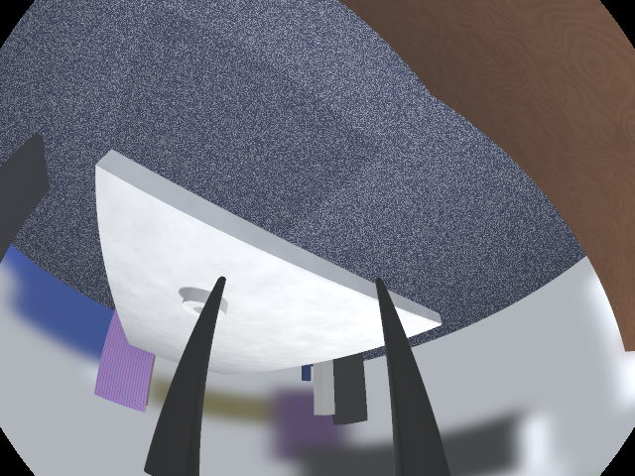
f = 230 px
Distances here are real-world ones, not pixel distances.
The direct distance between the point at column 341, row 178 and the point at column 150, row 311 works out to 99.6 cm.
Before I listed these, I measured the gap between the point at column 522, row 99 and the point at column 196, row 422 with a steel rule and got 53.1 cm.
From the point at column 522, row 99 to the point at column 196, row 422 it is 53.1 cm.
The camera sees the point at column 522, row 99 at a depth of 21.9 cm.
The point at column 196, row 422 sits 7.9 cm from the camera.
